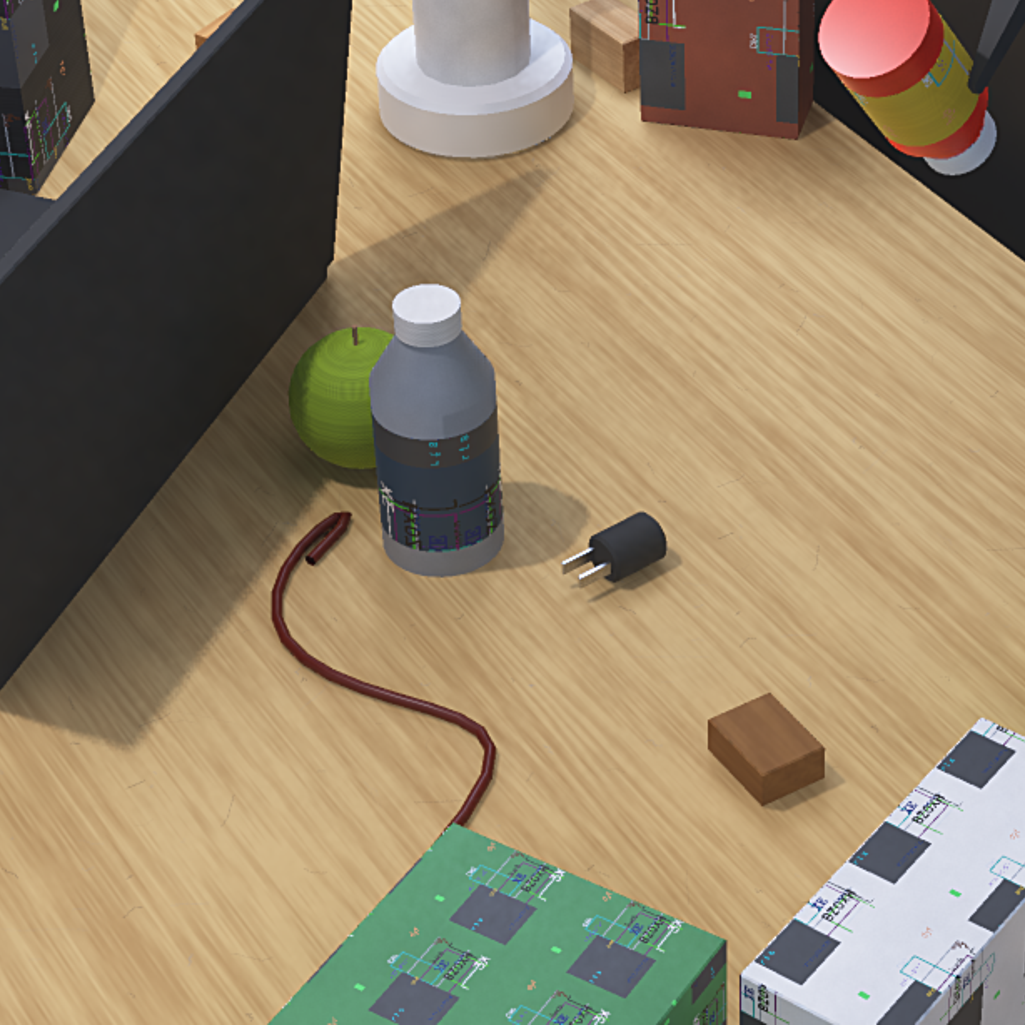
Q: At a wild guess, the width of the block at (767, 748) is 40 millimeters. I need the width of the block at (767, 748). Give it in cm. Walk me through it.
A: Depth ≈ 136.1 cm
Edge pixels: (730, 710), (802, 787)
Size in pixels = √((802 - 730)² + (787 - 710)²) = 105 px
Focal length ≈ 3220 px
Real size = depth × size in pixels / focal length = 136.1 × 105 / 3220 = 4.4 cm
